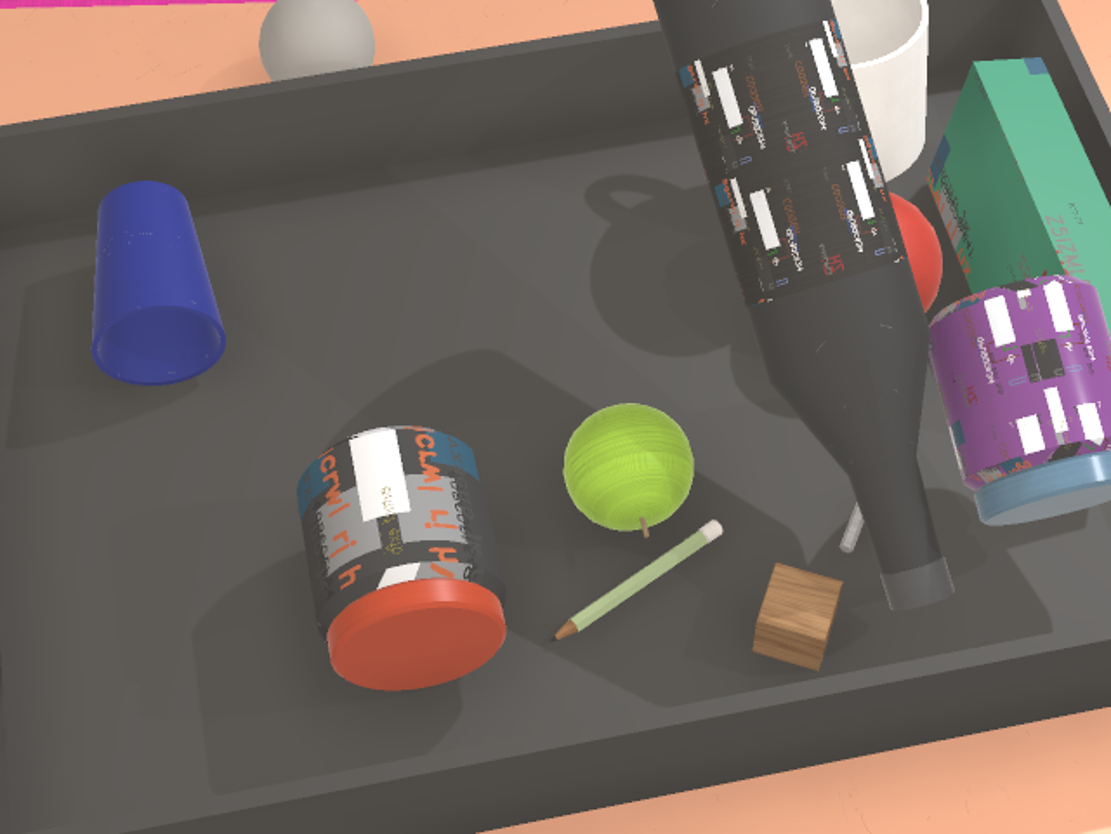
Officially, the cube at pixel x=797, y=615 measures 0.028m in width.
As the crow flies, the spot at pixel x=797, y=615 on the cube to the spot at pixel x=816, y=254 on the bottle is 0.146m.
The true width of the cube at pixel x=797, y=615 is 0.028m.
